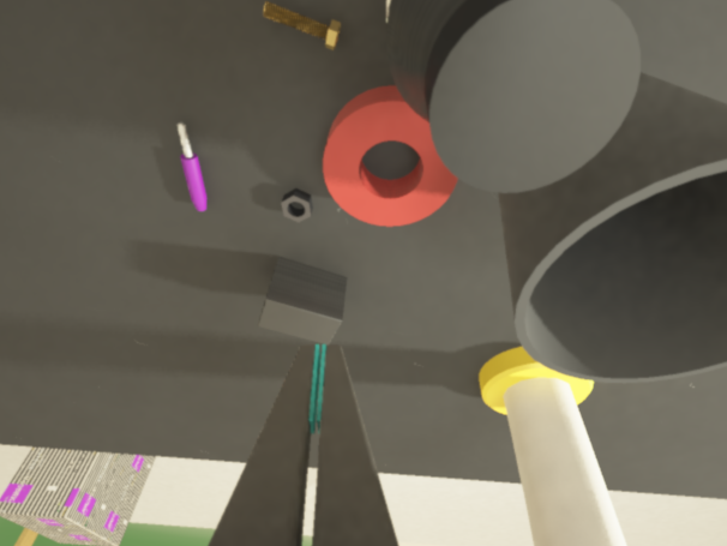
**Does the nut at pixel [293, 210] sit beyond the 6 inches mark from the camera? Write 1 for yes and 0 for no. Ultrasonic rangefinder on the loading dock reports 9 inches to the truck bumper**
1

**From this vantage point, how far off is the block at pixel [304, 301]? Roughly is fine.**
10 inches

